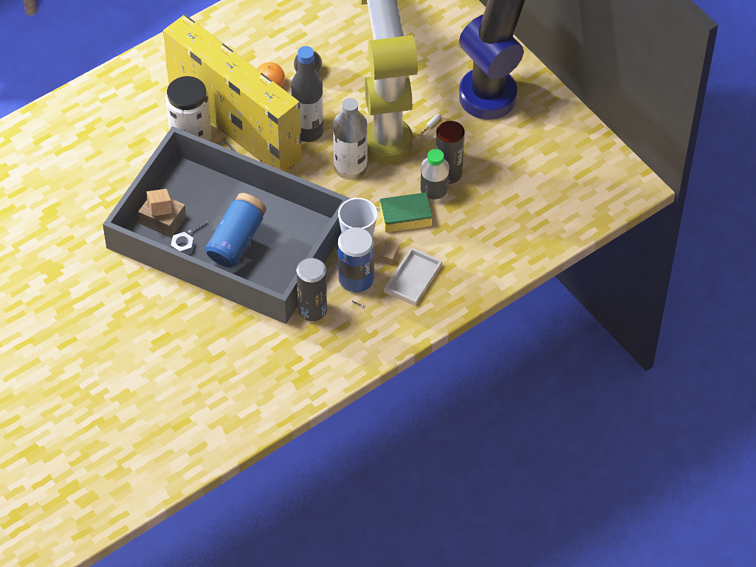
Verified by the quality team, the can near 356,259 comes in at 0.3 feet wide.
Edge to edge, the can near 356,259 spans 0.3 feet.
